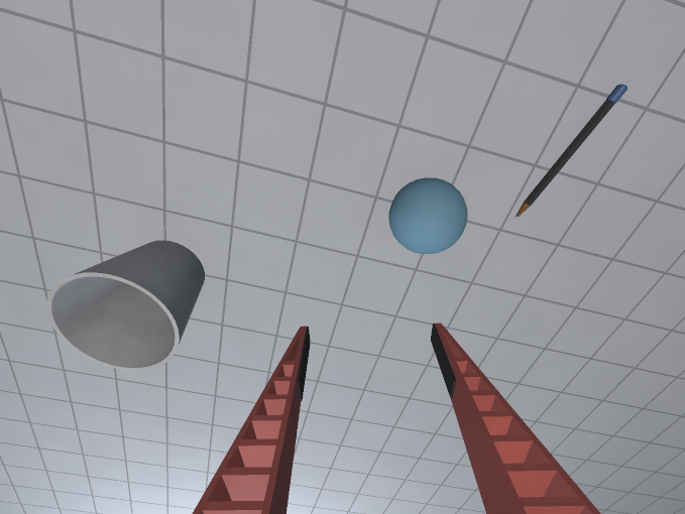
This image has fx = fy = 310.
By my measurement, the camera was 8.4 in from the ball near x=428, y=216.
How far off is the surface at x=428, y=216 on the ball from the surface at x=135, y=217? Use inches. 10 in
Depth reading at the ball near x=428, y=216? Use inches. 8.4 in
